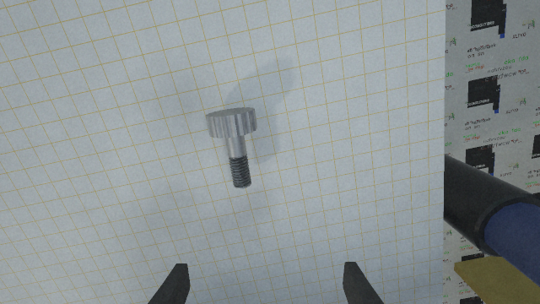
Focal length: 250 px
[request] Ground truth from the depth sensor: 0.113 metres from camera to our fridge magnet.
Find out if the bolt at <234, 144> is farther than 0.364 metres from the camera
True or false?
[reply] False.
